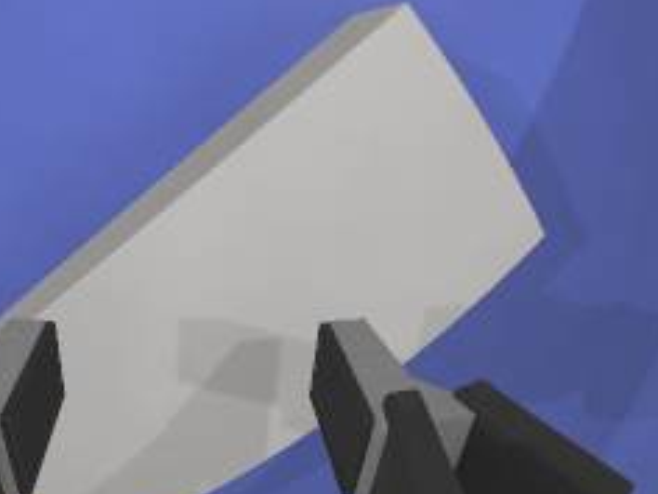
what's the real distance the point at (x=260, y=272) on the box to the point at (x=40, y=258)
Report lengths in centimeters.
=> 8.6 centimetres
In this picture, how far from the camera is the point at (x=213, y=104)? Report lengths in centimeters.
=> 15.9 centimetres
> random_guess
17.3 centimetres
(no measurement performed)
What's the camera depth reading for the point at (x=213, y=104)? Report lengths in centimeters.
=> 15.9 centimetres
